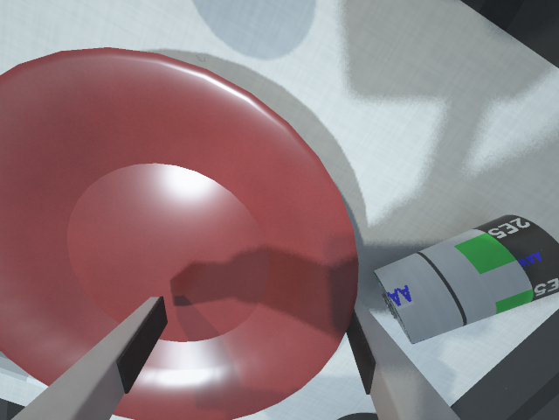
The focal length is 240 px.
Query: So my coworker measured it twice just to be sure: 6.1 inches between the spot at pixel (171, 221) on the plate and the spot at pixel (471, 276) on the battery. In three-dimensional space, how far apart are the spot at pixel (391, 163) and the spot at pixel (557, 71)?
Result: Straight line: 3.3 inches.
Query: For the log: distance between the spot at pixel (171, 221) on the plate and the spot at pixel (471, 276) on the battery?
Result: It comes to 6.1 inches.
